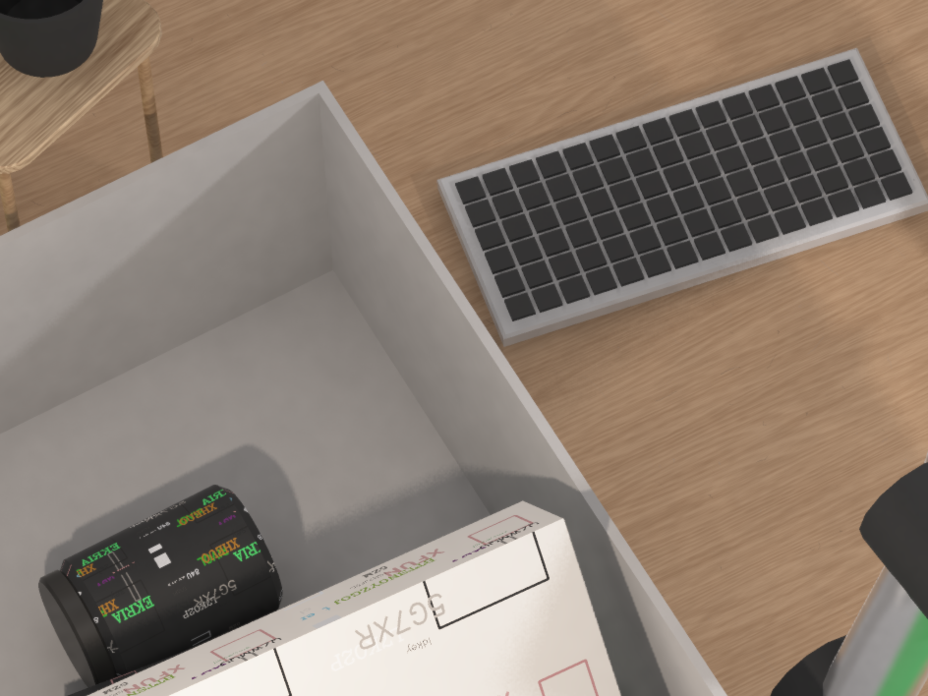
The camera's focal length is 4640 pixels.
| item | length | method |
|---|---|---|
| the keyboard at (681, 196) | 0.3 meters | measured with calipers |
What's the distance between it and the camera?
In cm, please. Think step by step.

Real size = 30.0 cm (from the question)
Endpoints: (469, 263), (894, 127)
Size in the image = sqrt((894 - 469)^2 + (263 - 127)^2) = 446 px
Distance from the camera = focal length * real size / size in the image = 4640 * 30.0 / 446 = 312.1 cm
